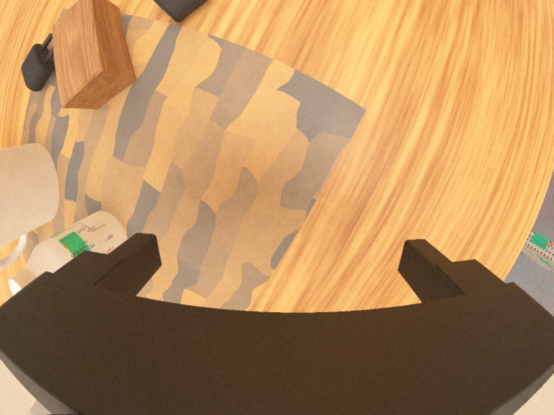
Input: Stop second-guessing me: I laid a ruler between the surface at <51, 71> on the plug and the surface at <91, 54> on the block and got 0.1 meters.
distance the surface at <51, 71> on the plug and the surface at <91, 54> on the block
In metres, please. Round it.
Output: 0.1 meters
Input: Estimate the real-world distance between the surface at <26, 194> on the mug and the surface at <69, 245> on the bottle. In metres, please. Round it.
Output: 0.08 meters
